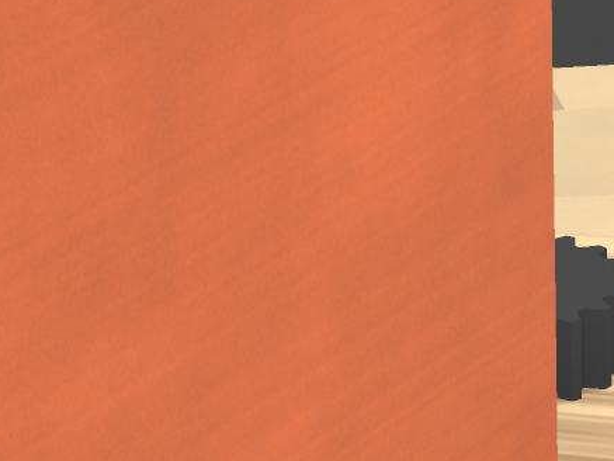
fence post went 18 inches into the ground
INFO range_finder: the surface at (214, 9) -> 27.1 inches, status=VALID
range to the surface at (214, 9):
27.1 inches.
